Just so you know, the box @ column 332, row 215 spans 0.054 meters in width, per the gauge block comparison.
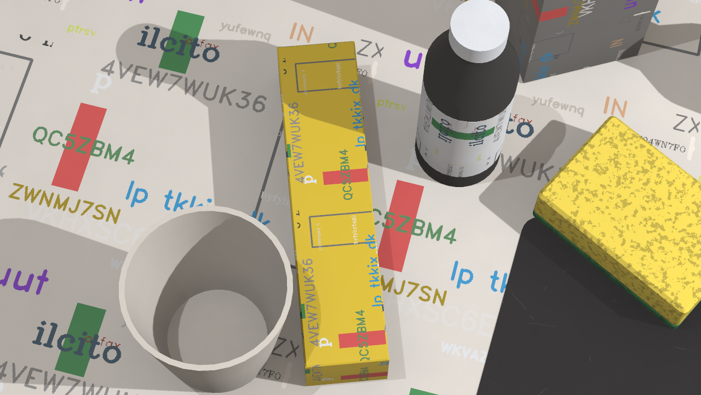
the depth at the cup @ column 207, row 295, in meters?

1.065 meters

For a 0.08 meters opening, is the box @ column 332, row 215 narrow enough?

Yep

